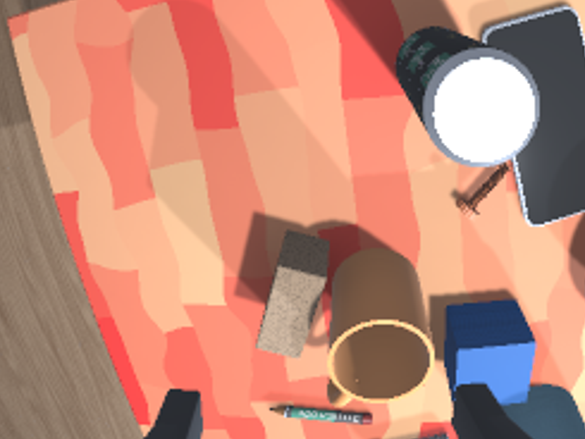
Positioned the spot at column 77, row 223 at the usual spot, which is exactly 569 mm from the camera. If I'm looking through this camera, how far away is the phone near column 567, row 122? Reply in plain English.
The camera is 465 mm from the phone near column 567, row 122.

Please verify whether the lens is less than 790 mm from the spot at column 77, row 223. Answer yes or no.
Yes

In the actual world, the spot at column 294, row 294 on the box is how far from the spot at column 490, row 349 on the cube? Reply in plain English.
It comes to 198 mm.

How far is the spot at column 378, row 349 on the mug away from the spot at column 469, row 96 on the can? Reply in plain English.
Straight line: 312 mm.

